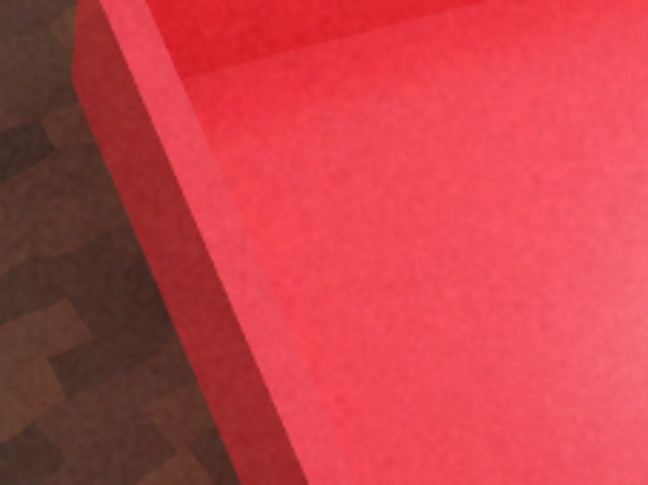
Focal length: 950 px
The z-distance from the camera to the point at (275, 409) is 0.165 metres.
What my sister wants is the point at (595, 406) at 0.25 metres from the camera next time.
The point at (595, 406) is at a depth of 0.235 metres.
